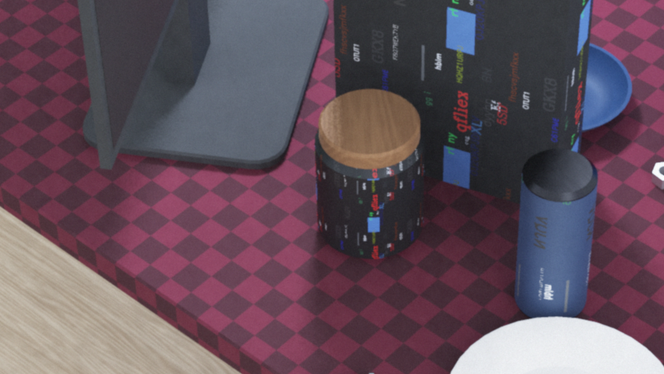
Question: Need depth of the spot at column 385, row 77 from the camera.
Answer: 1.55 m.

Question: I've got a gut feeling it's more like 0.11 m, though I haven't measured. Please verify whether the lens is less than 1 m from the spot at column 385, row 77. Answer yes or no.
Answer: No.

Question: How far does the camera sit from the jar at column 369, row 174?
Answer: 1.48 m.

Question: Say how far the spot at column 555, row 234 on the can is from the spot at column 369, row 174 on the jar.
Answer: 0.15 m.

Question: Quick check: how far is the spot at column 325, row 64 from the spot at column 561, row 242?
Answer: 0.36 m.

